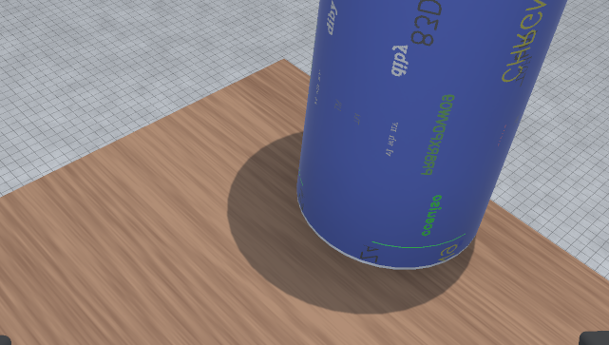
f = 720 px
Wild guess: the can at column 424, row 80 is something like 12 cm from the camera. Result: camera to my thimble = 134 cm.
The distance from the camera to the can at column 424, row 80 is 15 cm.
